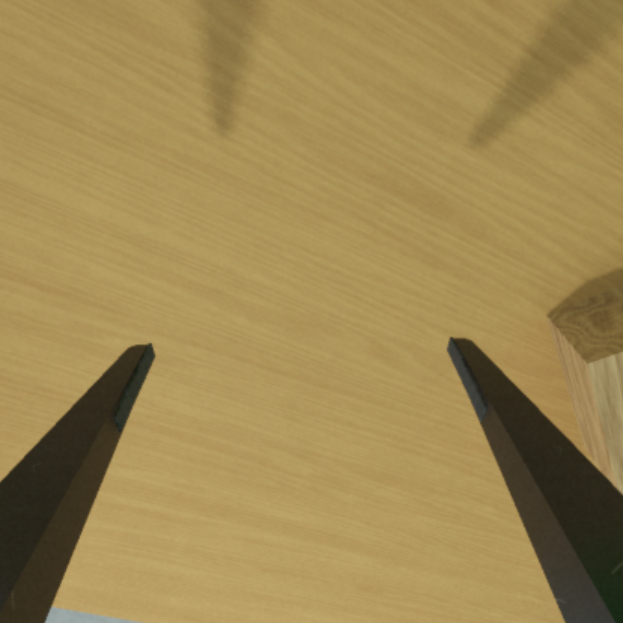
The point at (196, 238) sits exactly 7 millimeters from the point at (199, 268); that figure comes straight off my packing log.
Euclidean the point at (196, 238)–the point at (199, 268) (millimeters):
7
